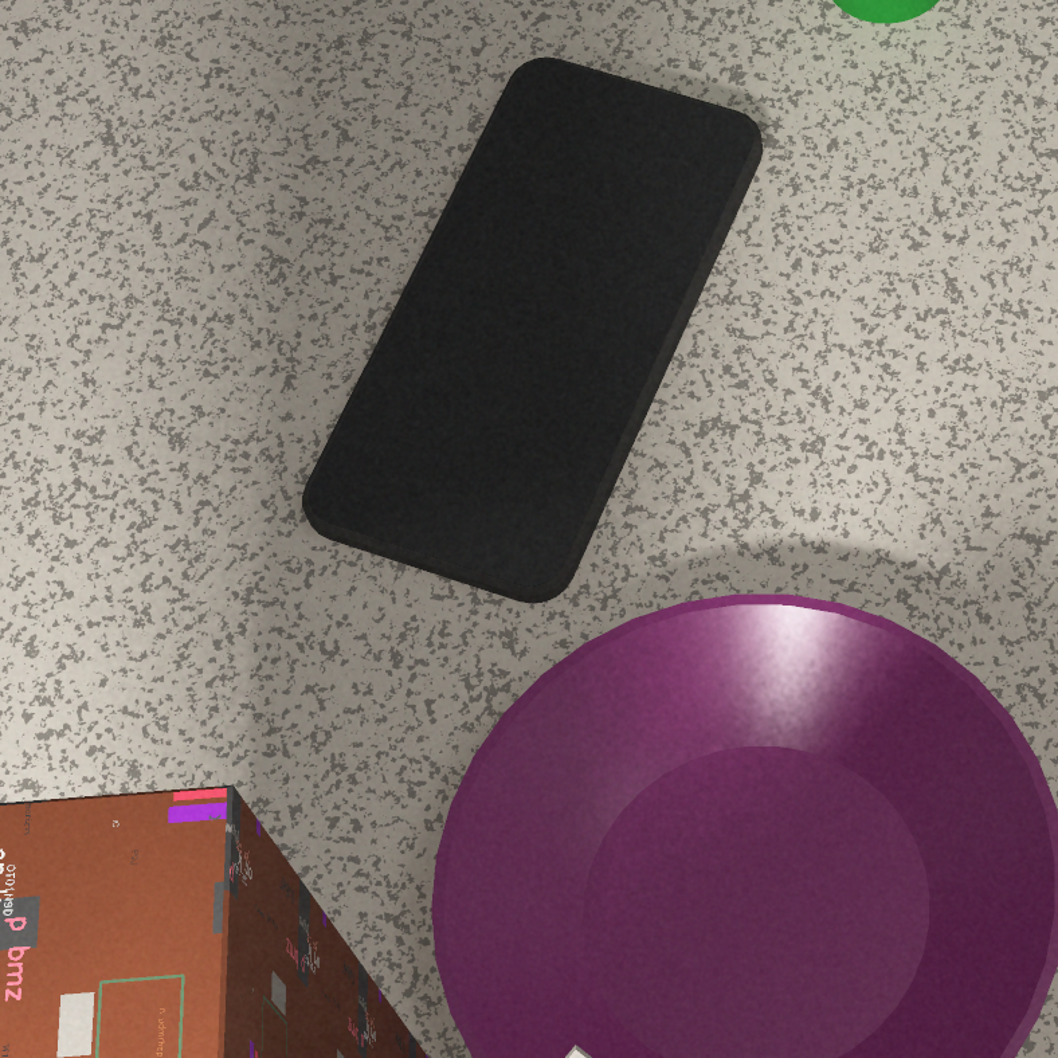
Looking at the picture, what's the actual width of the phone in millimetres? about 77 mm
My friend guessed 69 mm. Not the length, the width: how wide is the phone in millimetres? about 77 mm
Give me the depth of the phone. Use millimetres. about 759 mm
